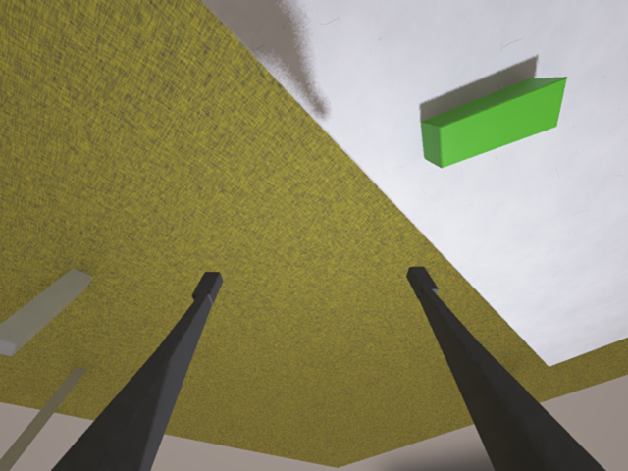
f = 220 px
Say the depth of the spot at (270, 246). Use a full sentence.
The spot at (270, 246) has a depth from the camera of 54.8 inches.
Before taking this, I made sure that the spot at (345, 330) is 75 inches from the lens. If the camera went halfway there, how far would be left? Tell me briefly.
That comes to 37.5 inches.
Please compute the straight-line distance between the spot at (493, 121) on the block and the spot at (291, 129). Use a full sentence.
The segment joining the spot at (493, 121) on the block and the spot at (291, 129) has a length of 37.9 inches.
